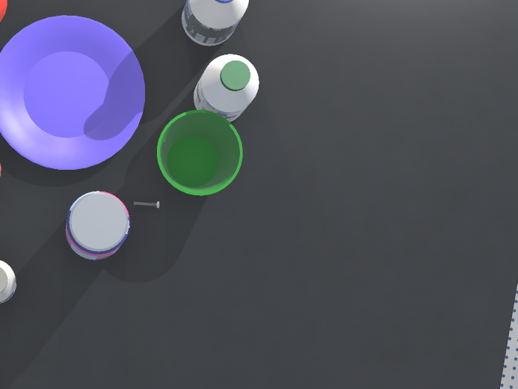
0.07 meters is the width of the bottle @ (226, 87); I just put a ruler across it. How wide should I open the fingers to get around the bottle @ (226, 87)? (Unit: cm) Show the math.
True size = 7.0 cm, as given
No estimate is needed, so the answer is 7.0 cm.
